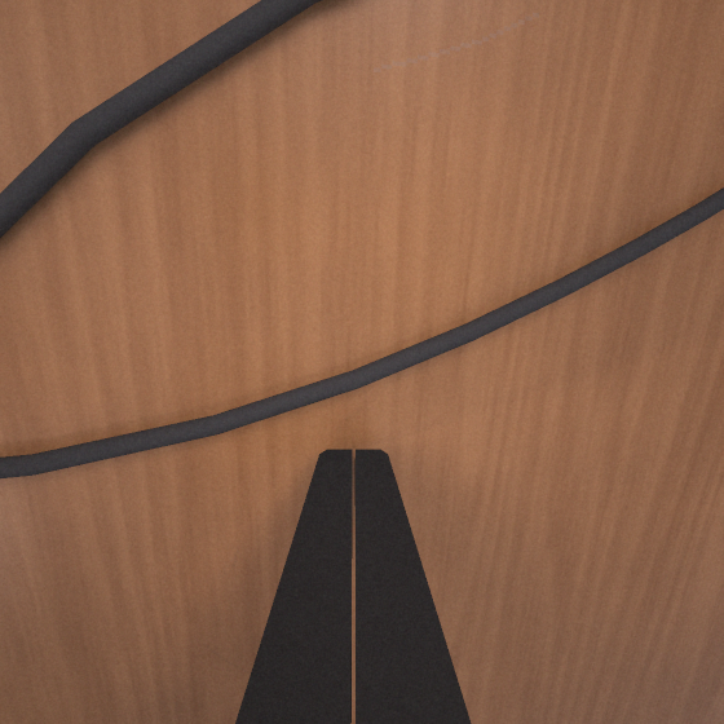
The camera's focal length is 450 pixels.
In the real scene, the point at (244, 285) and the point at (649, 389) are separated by 0.1 metres, point to point.
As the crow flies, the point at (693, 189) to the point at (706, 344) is 0.038 metres.
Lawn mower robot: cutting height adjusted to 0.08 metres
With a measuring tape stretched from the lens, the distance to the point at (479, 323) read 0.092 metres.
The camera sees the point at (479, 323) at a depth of 0.092 metres.
